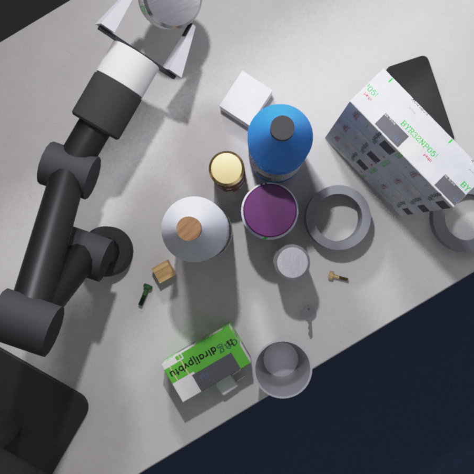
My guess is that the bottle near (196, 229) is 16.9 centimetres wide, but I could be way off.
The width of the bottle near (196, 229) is 9 centimetres.
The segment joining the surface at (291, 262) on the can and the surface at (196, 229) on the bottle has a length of 22.2 centimetres.
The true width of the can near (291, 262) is 5.5 centimetres.
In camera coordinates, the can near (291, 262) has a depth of 104.8 centimetres.
